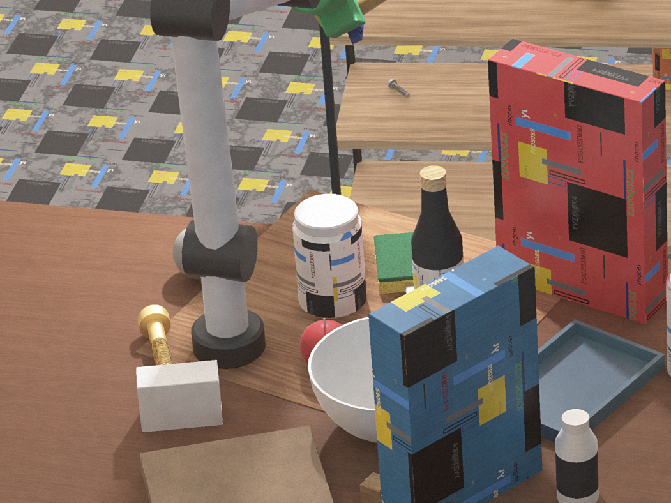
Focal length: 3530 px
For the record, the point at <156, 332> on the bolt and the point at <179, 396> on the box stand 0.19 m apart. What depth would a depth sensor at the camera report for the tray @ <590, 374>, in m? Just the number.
4.9
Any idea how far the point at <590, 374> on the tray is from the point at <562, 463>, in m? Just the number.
0.3
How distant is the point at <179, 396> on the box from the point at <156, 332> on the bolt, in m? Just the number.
0.19
